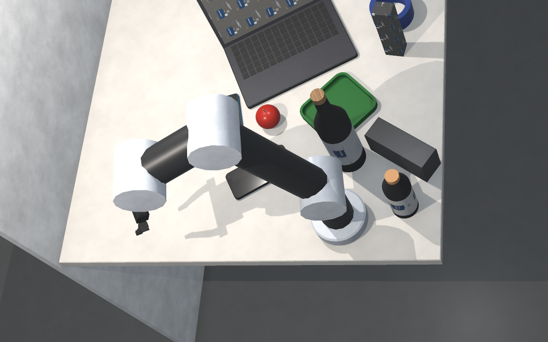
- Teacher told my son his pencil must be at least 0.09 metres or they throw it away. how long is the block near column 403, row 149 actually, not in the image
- 0.17 metres
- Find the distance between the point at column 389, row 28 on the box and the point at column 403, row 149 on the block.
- 0.29 metres
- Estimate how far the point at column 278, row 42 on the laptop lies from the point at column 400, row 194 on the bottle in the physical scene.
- 0.6 metres
